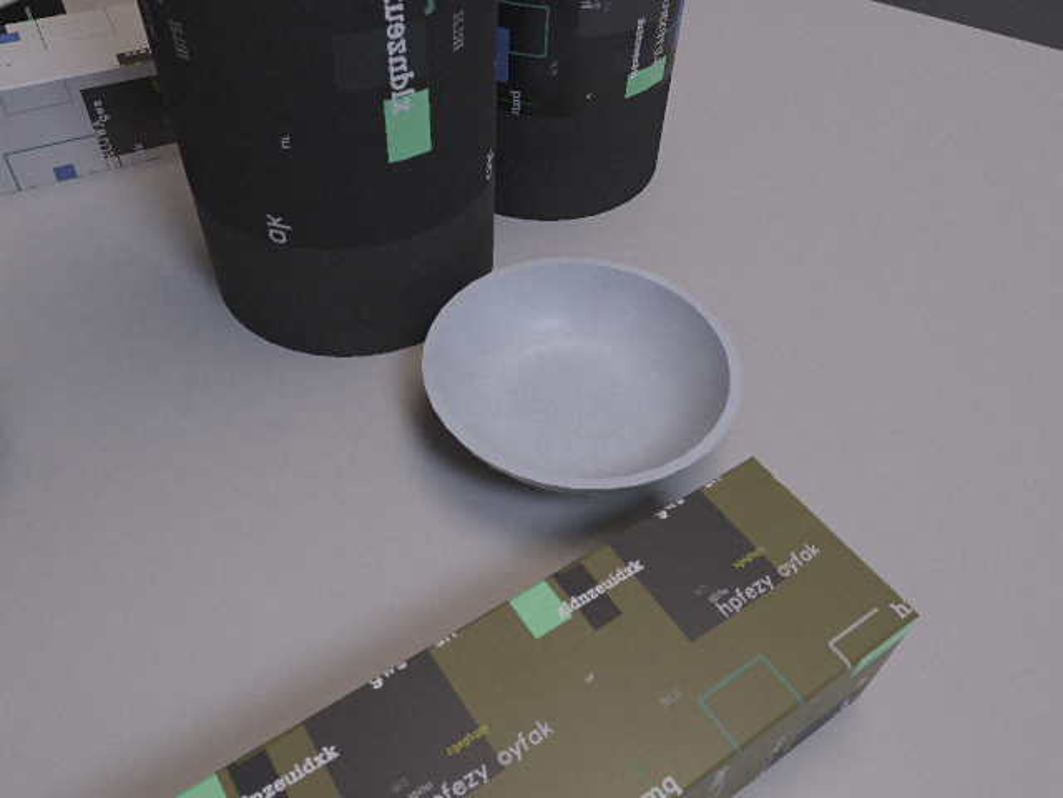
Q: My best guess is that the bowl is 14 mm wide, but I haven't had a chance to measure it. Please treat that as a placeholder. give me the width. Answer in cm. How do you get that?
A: Distance ≈ 23.4 cm
Endpoints: (424, 375), (741, 375)
Size in the image = 741 − 424 = 317 px
Focal length ≈ 910 px
True size = distance × size in the image / focal length = 23.4 × 317 / 910 = 8.2 cm
